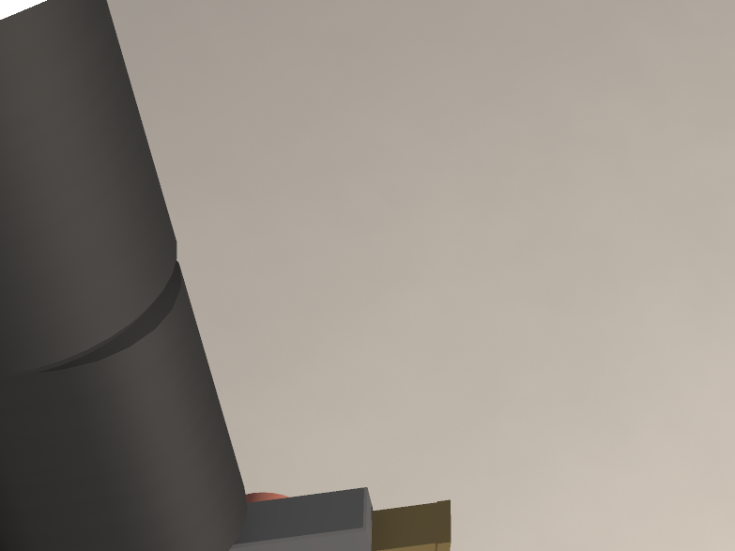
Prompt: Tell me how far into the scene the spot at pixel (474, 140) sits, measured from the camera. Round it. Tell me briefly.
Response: Depth: 108 centimeters.

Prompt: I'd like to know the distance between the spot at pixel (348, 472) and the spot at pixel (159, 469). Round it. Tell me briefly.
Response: Approximately 57 centimeters.

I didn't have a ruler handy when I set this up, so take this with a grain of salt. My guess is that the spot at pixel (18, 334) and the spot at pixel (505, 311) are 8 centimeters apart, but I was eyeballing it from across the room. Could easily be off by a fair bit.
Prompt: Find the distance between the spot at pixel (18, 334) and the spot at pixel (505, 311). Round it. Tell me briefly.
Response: About 65 centimeters.

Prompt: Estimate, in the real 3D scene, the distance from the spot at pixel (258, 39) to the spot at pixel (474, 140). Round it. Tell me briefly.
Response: 11 centimeters

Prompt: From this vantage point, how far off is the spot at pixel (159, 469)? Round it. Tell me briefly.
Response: I'd say 43 centimeters.

